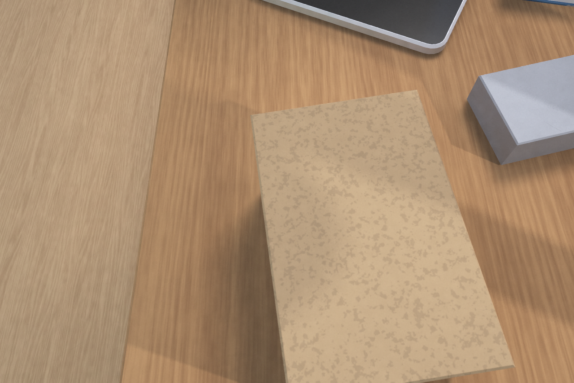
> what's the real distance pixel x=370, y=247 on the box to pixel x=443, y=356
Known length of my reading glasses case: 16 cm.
The segment joining pixel x=370, y=247 on the box and pixel x=443, y=356 has a length of 4.1 cm.
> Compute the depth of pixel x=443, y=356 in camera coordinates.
The distance from the camera to pixel x=443, y=356 is 13.5 cm.
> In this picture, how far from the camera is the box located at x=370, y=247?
Measured from the camera, the box located at x=370, y=247 is 15.2 cm away.
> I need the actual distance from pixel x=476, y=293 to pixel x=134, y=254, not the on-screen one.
Between pixel x=476, y=293 and pixel x=134, y=254, the distance is 84.7 cm.
